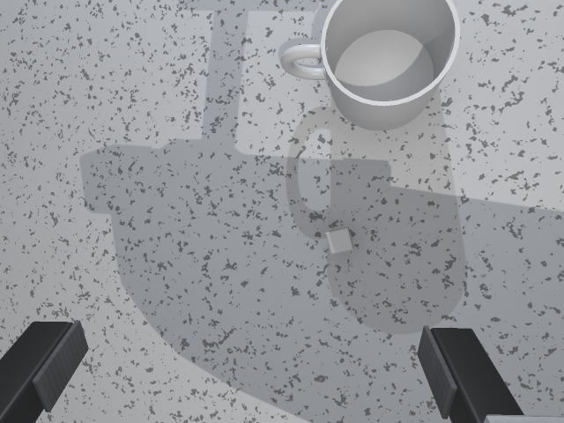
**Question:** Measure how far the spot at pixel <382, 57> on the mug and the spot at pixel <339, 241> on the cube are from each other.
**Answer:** Just about 166 millimeters.

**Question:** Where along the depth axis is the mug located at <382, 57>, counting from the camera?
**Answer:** Close to 328 millimeters.

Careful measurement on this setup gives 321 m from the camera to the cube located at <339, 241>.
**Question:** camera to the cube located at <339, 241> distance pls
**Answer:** I think there's been a mix-up: it looks like 321 millimeters, not 321 m.

